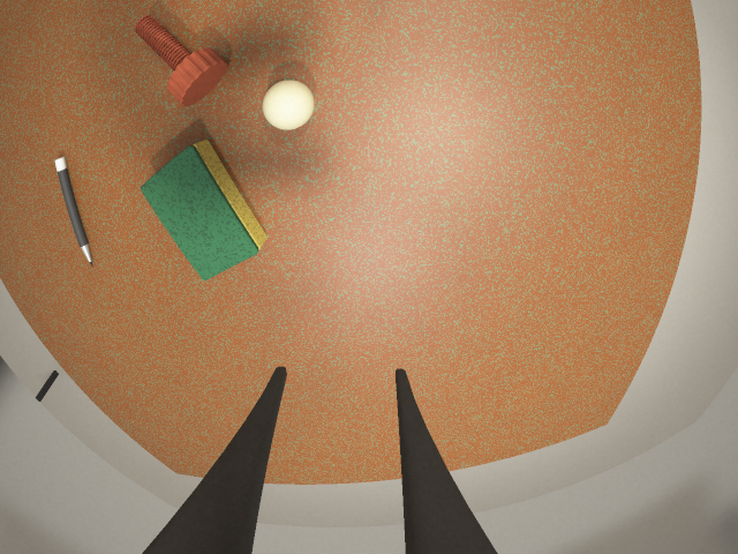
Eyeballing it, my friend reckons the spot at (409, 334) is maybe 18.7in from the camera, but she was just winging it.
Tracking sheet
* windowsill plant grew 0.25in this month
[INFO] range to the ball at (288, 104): 7.6in
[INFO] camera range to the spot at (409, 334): 14.2in
